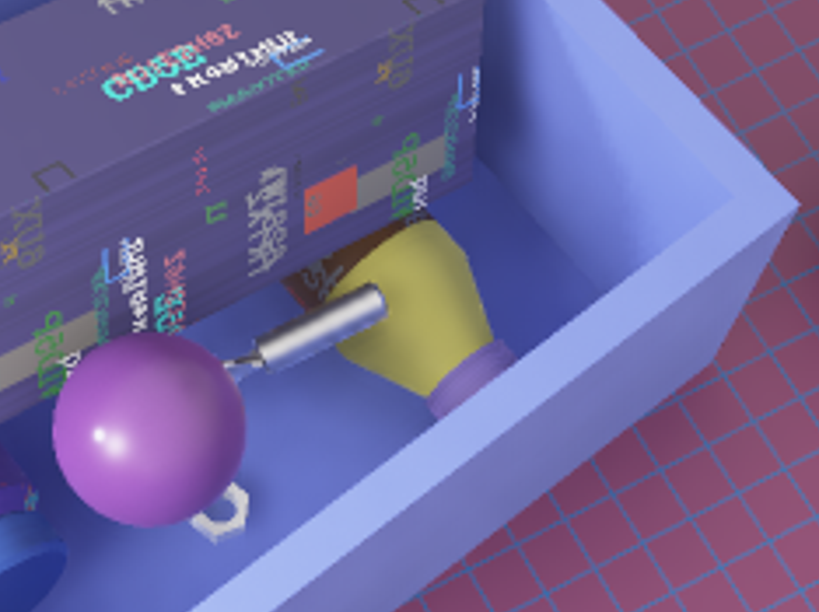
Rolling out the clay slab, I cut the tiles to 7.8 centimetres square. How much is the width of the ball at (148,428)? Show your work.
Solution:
Distance ≈ 63.8 cm
Edges: (54, 430), (246, 430)
Span in the image = 246 - 54 = 192 px
Focal length ≈ 2450 px
Physical span = distance * span in the image / focal length = 63.8 * 192 / 2450 = 5.0 cm
